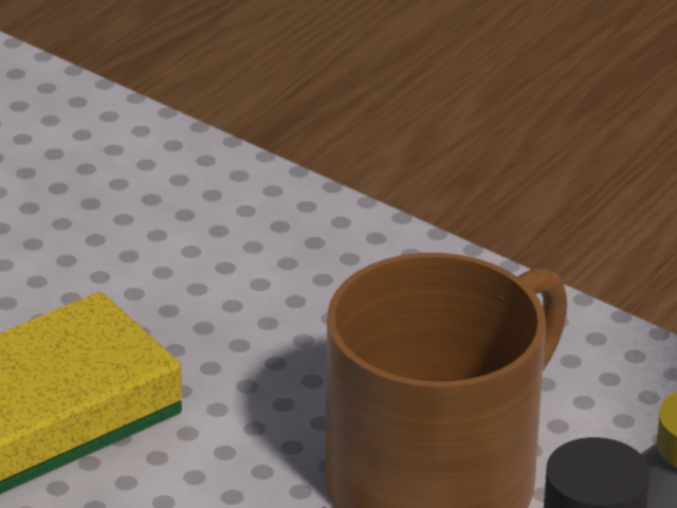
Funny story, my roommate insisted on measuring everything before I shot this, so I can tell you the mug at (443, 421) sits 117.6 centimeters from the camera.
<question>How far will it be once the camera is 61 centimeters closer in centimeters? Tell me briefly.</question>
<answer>It works out to 56.6 centimeters.</answer>
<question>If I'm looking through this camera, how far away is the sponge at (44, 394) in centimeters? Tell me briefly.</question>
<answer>The depth is 124.5 centimeters.</answer>
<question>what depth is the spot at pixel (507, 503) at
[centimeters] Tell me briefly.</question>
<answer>121.6 centimeters from the camera.</answer>
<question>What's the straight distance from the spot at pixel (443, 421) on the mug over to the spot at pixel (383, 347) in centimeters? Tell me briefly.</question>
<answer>8.3 centimeters</answer>
